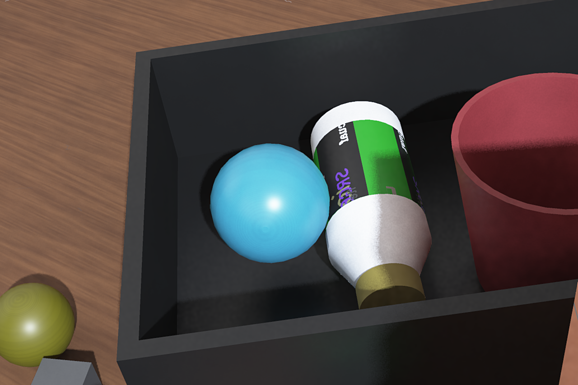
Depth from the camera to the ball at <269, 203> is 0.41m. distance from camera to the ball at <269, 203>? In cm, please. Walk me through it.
Distance = 41.0 cm, as given
There's nothing to calculate: the depth is 41.0 cm.
